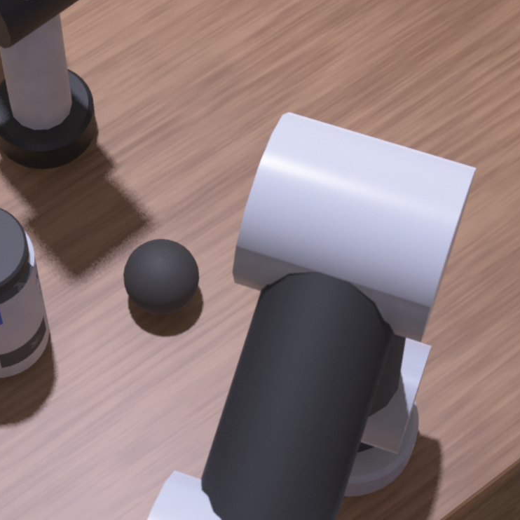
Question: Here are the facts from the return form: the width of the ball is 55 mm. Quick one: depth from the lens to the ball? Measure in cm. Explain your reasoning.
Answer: Actual span ≈ 5.5 cm (your figure)
Opposite edges: (123, 276), (198, 276)
Span in the image = 198 - 123 = 75 px
Focal length ≈ 1610 px
Depth = focal length * actual span / span in the image = 1610 * 5.5 / 75 = 118.1 cm
